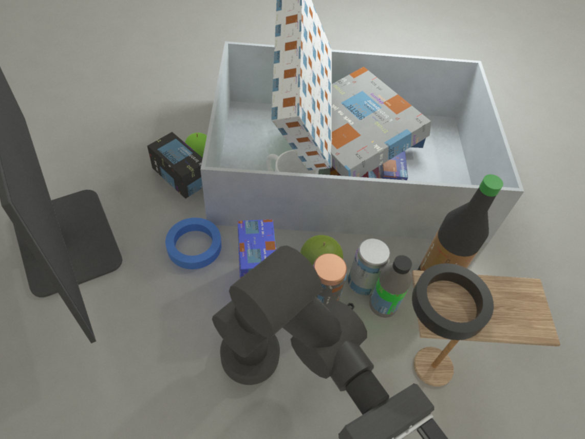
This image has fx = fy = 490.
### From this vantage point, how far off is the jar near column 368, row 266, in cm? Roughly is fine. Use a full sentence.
The camera sees the jar near column 368, row 266 at a depth of 87 cm.

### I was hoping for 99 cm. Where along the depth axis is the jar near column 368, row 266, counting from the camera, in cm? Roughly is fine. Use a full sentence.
The depth at the jar near column 368, row 266 is 87 cm.

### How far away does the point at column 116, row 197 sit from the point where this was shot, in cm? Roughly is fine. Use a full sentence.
The distance from the camera to the point at column 116, row 197 is 105 cm.

